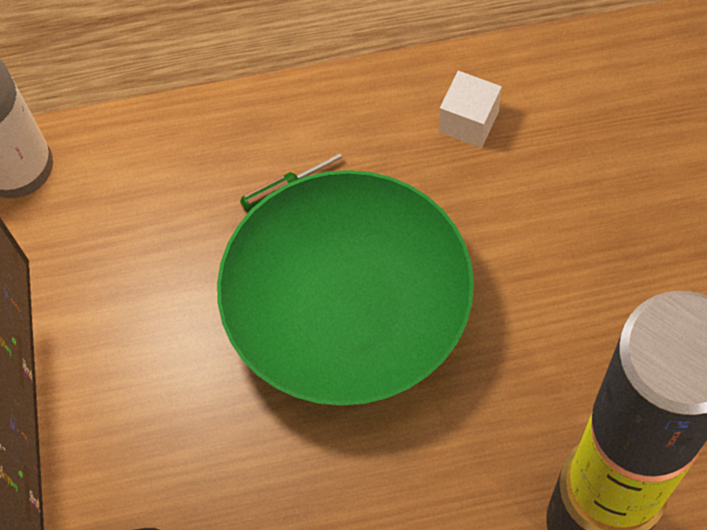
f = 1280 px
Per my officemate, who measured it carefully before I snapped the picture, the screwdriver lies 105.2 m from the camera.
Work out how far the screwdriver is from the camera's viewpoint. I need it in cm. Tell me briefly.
105.2 m can't be right. It looks like about 105.2cm.
